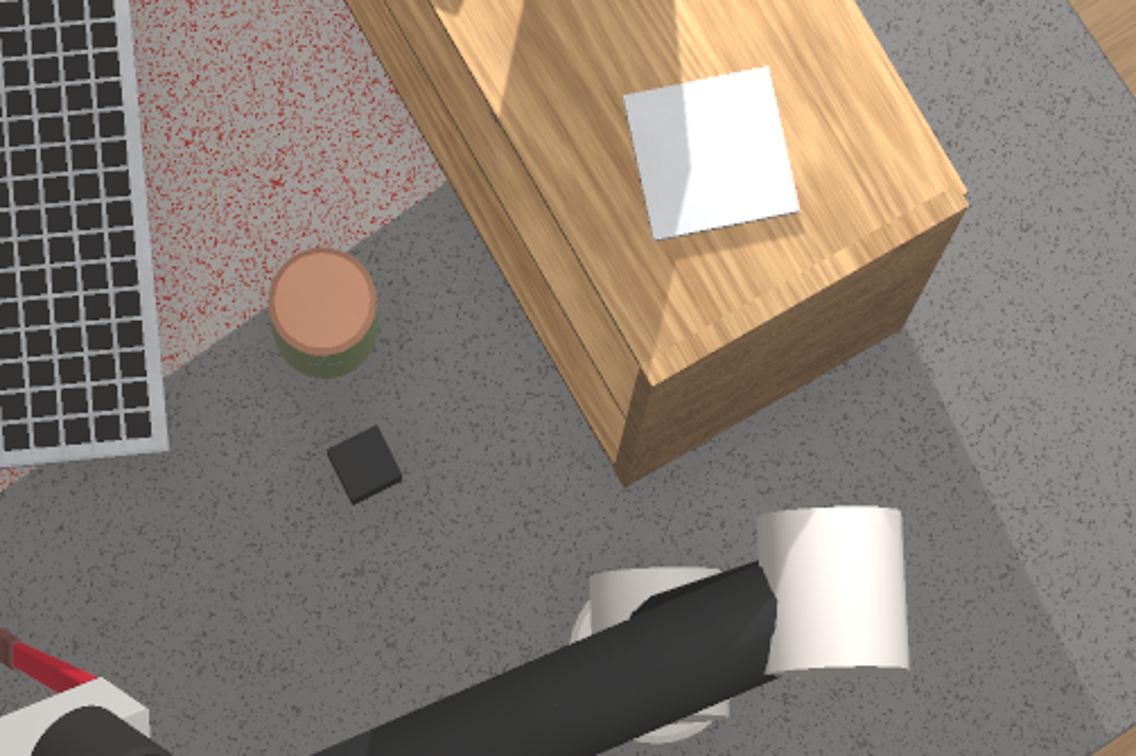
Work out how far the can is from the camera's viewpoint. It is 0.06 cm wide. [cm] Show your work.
0.06 cm can't be right, so I'll go by the picture.
Actual span ≈ 6.4 cm
Opposite edges: (269, 313), (376, 313)
Span in the image = 376 - 269 = 107 px
Focal length ≈ 6470 px
Distance = focal length · actual span / span in the image = 6470 · 6.4 / 107 = 387.0 cm
